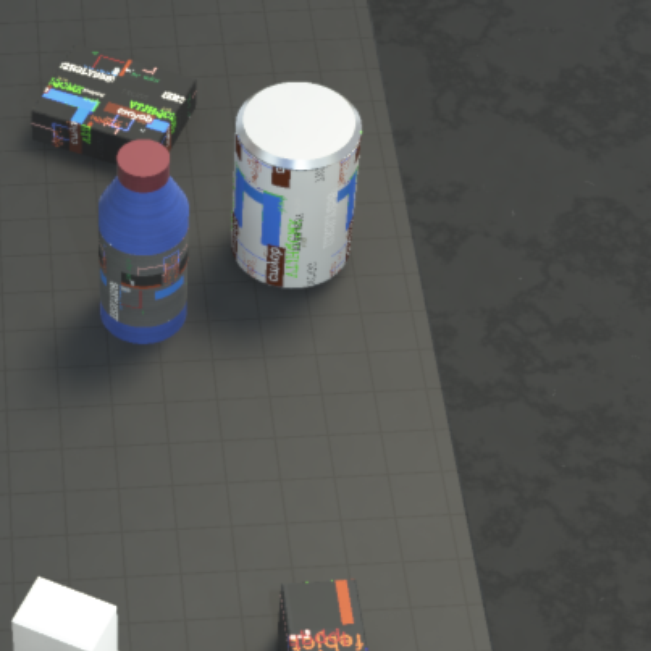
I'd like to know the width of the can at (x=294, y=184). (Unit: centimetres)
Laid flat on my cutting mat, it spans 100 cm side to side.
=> 100 cm can't be right. It looks like about 7.2 cm.
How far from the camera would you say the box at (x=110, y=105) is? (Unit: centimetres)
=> 152.2 cm.
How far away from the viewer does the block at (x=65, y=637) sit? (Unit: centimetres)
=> 106.4 cm.
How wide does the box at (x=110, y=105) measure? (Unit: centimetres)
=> 9.2 cm.
